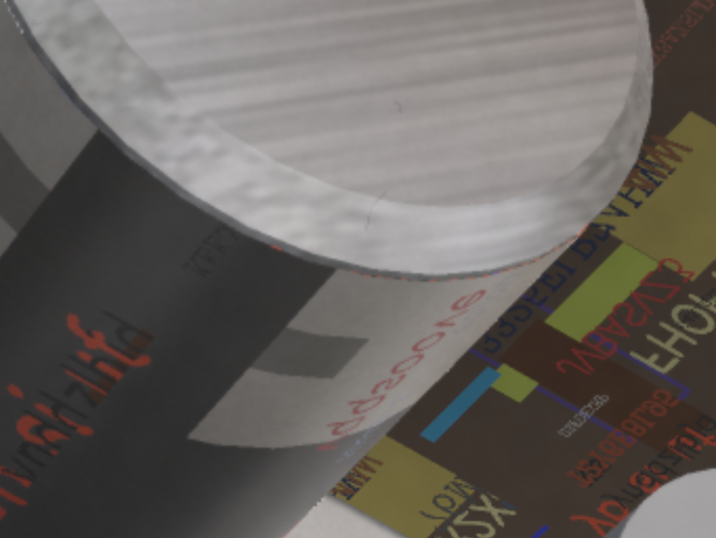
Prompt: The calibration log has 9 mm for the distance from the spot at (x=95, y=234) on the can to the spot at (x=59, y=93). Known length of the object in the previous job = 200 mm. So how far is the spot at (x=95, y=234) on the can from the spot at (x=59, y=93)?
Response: 9 mm

